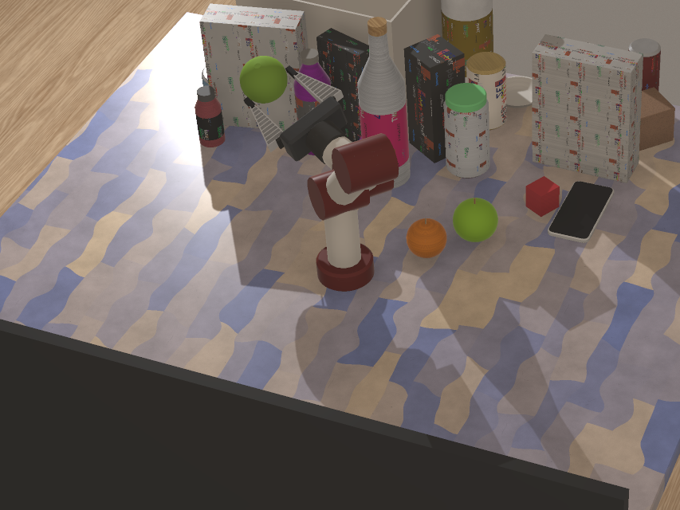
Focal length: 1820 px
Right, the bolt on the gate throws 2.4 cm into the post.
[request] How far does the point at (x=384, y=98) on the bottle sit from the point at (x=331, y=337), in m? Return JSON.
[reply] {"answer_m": 0.41}
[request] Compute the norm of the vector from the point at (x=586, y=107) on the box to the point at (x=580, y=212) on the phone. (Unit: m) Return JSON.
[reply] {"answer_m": 0.17}
